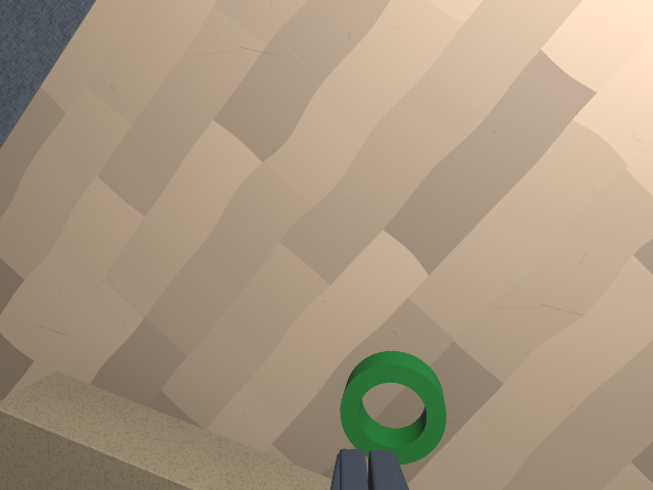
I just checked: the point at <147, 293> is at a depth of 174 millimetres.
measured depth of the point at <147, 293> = 174 millimetres.
